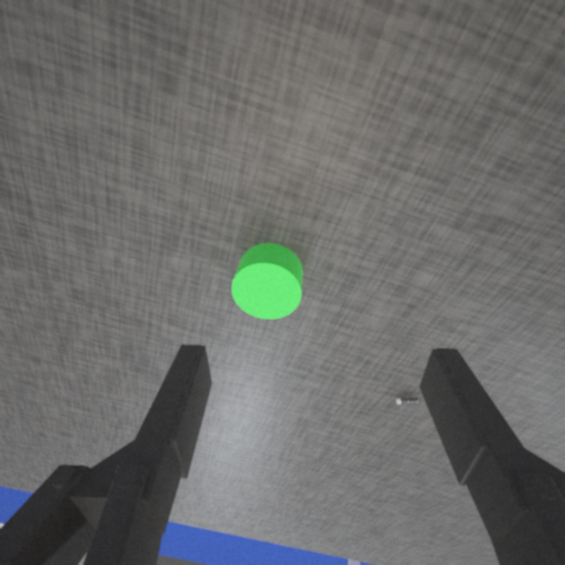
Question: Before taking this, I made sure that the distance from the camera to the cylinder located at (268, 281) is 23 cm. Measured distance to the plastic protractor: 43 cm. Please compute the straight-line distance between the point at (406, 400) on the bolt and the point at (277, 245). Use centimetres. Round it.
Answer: around 22 cm

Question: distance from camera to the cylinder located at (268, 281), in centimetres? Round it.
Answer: 23 cm

